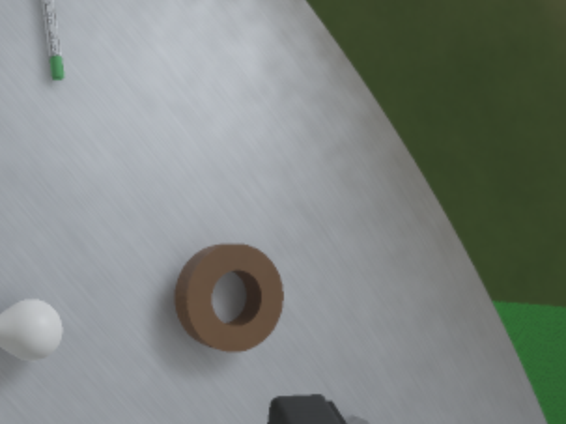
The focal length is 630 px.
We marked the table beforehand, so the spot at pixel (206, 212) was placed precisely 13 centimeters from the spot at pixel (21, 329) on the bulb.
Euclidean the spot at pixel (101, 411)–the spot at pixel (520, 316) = 184 centimeters
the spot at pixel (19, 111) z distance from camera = 31 centimeters
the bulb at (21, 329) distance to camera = 28 centimeters
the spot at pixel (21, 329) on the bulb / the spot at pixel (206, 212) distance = 13 centimeters
